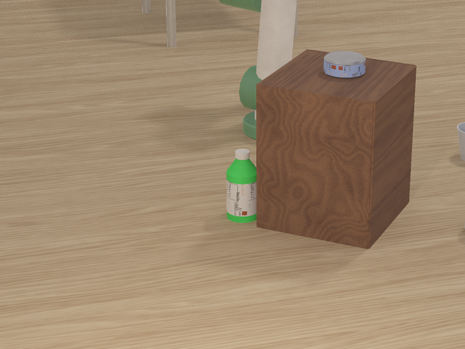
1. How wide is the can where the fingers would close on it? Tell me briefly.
Around 0.08 metres, I'd say.
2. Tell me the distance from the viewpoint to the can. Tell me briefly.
It's about 2.47 metres away.
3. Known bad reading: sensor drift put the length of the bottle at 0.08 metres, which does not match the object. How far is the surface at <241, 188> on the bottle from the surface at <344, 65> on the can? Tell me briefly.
My estimate is 0.34 metres.
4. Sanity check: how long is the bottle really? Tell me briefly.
Maybe 0.16 metres.
